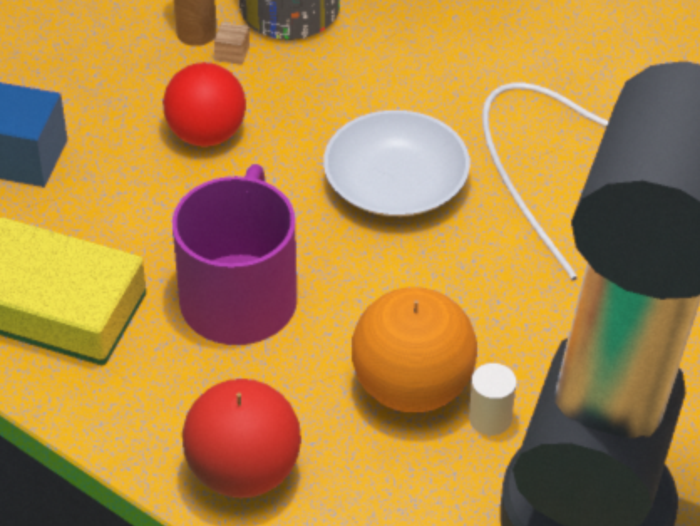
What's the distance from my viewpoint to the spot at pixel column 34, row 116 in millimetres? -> Roughly 1414 millimetres.
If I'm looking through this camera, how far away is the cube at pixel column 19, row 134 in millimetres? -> Its depth is about 1401 millimetres.
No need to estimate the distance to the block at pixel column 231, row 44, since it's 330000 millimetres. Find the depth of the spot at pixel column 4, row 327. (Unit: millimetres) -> I'd estimate 1333 millimetres.
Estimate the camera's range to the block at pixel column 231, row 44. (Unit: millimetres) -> It looks closer to 1511 millimetres, so I'd double-check that 330000 millimetres.
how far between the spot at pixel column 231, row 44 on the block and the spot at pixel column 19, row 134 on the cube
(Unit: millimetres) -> Around 199 millimetres.
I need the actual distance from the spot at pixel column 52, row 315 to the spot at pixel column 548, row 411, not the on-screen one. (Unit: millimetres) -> About 357 millimetres apart.
